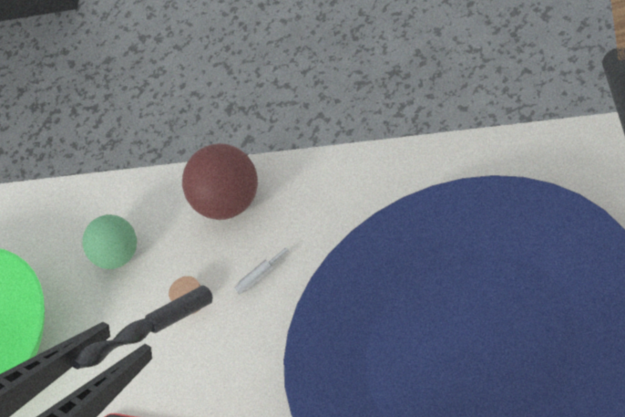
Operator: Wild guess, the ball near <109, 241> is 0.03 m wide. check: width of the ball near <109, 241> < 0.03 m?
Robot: No
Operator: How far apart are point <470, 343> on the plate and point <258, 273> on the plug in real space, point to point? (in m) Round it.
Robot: 0.18 m
